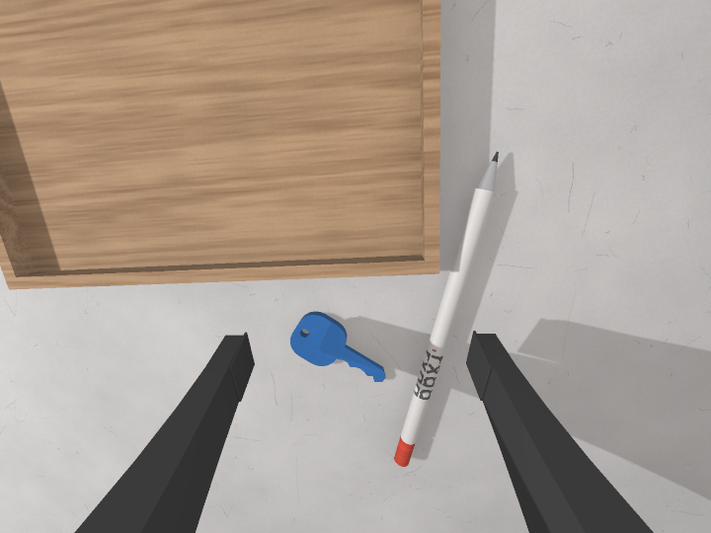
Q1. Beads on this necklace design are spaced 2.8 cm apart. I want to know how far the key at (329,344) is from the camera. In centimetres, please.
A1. 13.7 cm

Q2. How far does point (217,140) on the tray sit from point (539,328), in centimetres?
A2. 14.8 cm

